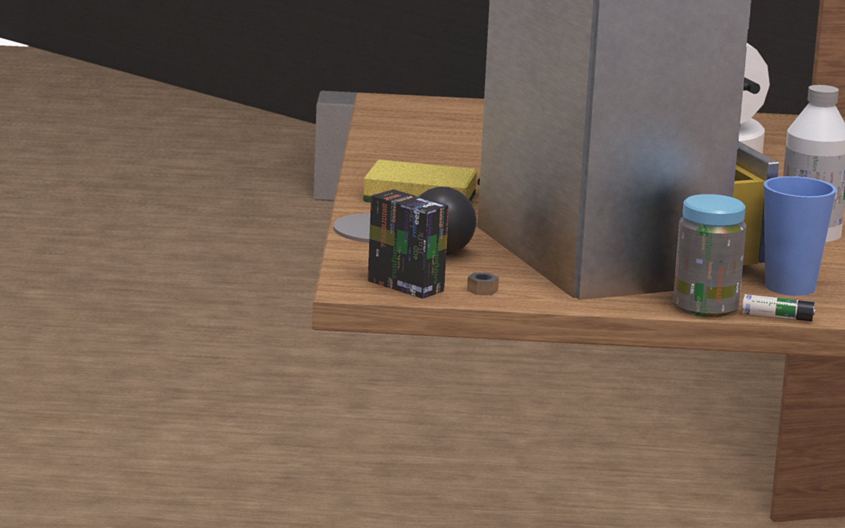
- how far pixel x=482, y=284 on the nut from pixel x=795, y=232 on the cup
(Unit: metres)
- 0.3 m
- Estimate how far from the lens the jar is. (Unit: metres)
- 2.29 m
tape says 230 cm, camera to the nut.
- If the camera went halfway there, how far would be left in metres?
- 1.15 m
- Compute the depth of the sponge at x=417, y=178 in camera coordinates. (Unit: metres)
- 2.56 m
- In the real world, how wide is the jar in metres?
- 0.06 m
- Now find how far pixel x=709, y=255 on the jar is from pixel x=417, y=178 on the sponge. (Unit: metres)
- 0.41 m
